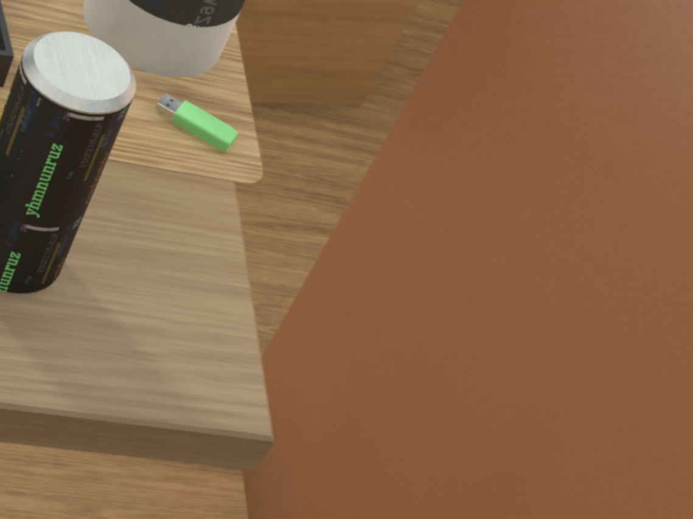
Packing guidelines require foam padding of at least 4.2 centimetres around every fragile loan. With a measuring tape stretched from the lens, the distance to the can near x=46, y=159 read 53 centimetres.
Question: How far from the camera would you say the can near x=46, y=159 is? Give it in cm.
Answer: 53 cm.

